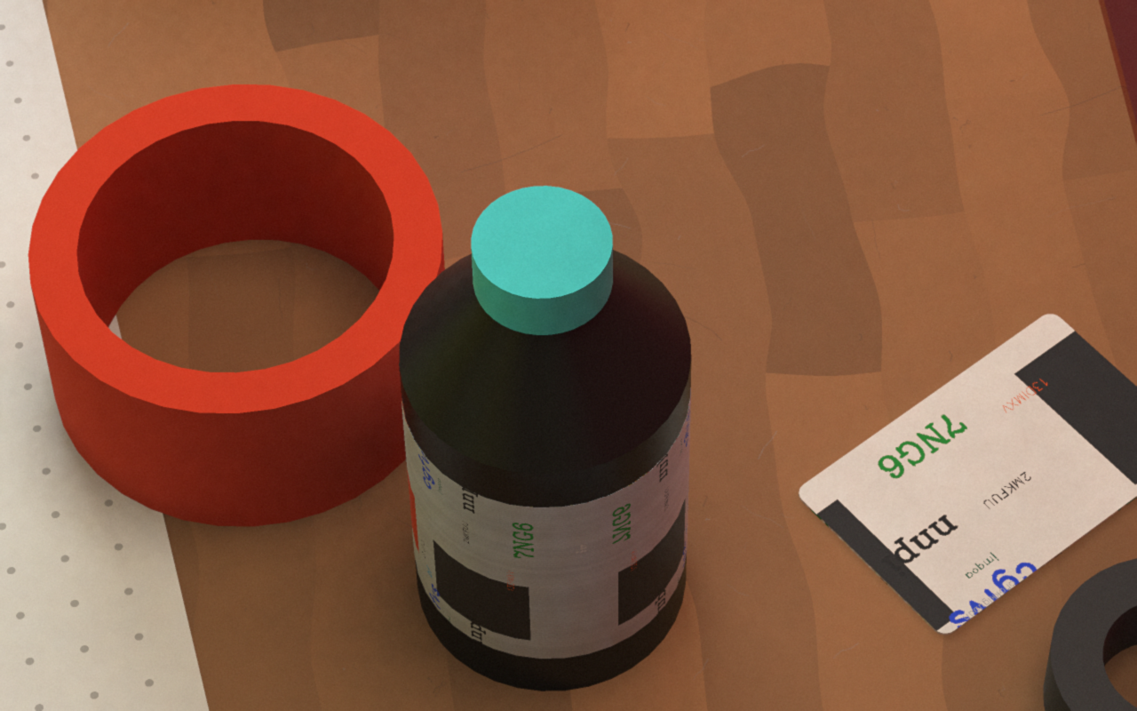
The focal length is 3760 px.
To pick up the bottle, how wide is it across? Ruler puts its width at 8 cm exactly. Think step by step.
Real size ≈ 8.0 cm, as given
There's nothing to calculate: the width is 8.0 cm.
